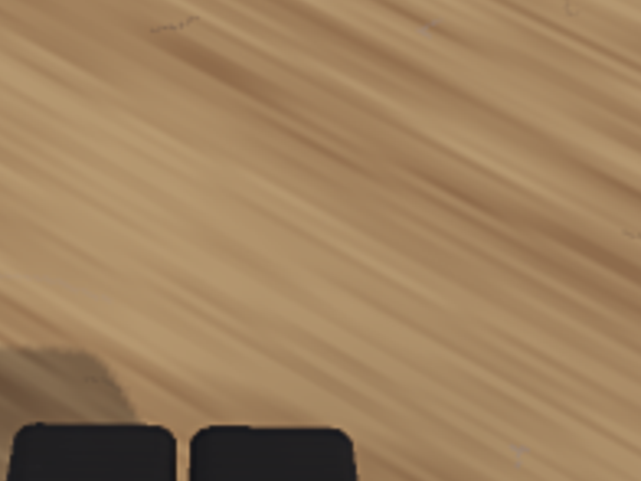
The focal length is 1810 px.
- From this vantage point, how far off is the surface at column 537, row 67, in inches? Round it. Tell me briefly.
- Roughly 5in from the viewpoint.
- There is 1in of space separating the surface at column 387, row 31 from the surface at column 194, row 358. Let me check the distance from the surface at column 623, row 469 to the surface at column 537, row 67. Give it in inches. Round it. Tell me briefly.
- Straight line: 1in.
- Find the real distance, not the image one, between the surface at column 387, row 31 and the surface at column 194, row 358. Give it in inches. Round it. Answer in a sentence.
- It comes to 1in.
